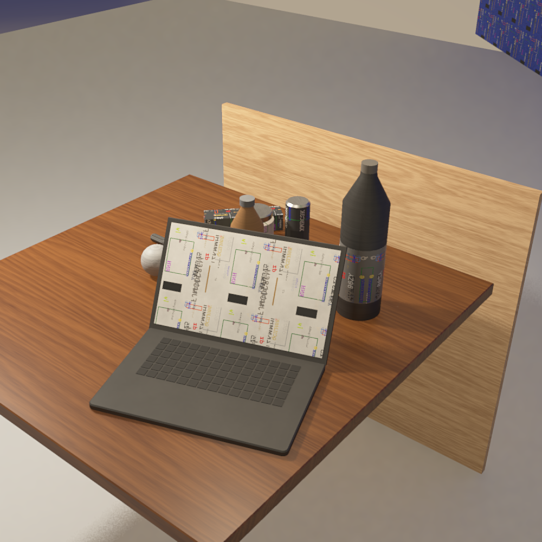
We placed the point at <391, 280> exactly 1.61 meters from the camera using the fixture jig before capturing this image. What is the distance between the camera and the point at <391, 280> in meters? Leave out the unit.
1.61
